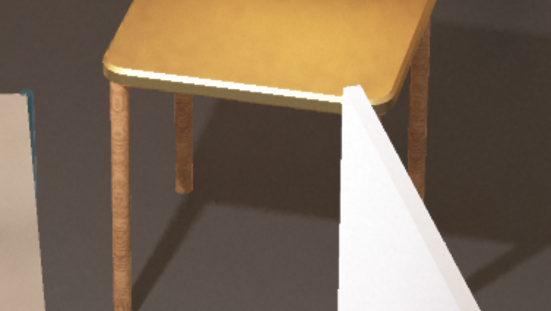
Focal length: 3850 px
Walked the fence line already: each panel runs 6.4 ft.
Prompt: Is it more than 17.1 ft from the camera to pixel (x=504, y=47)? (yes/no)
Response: yes

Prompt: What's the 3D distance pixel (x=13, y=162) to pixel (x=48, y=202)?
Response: Just about 8.3 ft.

